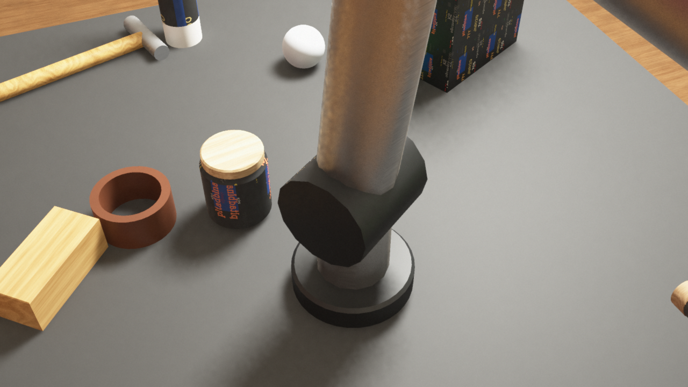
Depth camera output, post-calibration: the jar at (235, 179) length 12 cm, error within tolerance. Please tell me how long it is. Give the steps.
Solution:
Real size = 12.0 cm (given)
Answer: 12.0 cm
